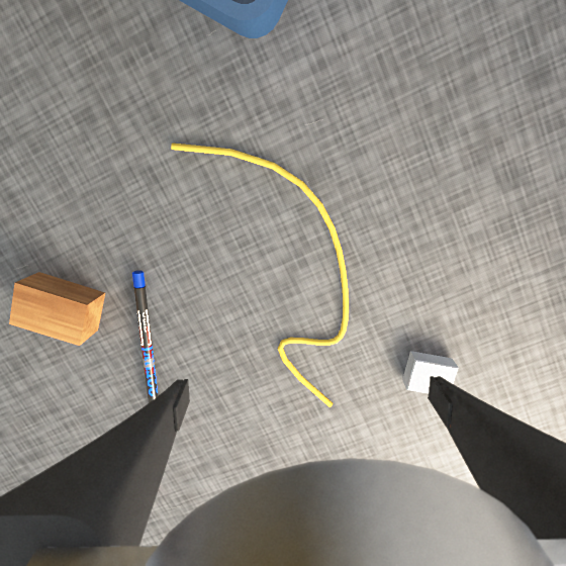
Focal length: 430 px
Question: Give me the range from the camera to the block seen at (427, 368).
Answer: It's roughly 32.6 cm from the lens.

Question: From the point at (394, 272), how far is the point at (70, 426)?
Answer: I get 30.6 cm.

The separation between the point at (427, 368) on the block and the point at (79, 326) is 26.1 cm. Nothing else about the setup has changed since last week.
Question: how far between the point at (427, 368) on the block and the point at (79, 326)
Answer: I get 26.1 cm.

